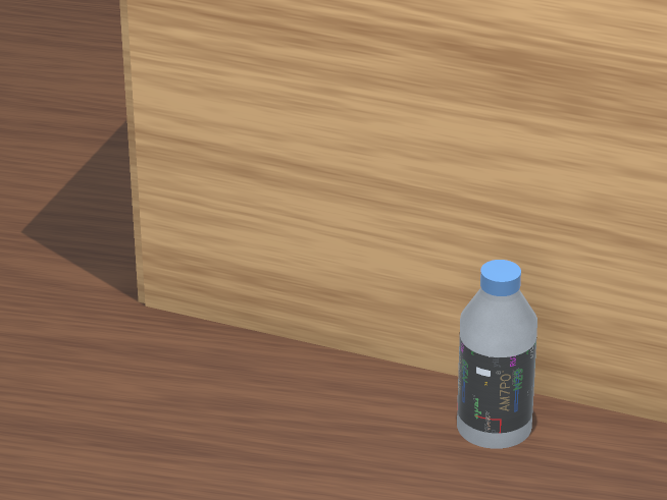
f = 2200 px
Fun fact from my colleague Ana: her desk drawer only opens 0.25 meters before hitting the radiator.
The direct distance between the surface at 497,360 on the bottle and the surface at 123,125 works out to 0.6 meters.
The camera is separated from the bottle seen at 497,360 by 1.65 meters.
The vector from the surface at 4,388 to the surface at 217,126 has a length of 0.27 meters.
